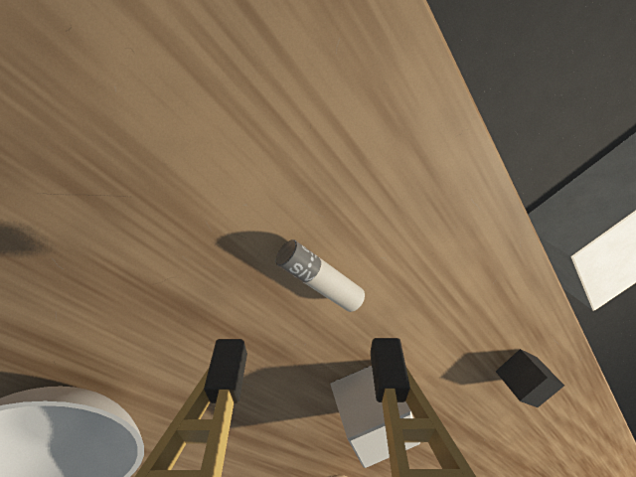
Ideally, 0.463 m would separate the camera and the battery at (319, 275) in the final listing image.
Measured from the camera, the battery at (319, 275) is 0.16 m away.
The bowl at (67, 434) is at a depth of 0.187 m.
